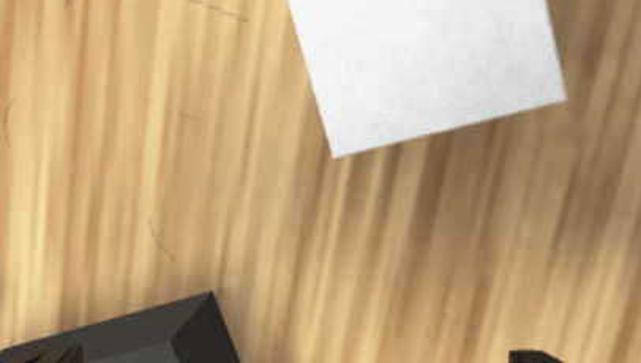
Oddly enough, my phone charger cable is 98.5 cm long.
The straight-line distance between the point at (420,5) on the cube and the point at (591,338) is 8.6 cm.
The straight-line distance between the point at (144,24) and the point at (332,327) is 7.5 cm.
